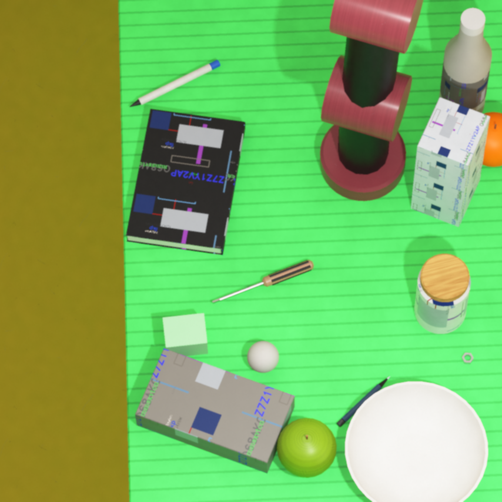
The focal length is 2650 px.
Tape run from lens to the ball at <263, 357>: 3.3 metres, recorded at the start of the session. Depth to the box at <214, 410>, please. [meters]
3.27 m

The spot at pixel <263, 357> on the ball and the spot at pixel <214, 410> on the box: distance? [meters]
0.09 m

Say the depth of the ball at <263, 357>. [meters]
3.3 m

